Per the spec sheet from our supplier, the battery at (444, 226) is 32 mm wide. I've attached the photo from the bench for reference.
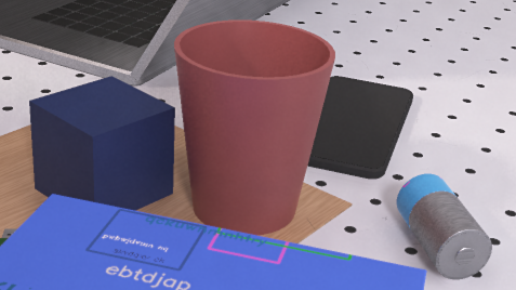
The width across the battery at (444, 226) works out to 32 mm.
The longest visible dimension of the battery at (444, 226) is 67 mm.
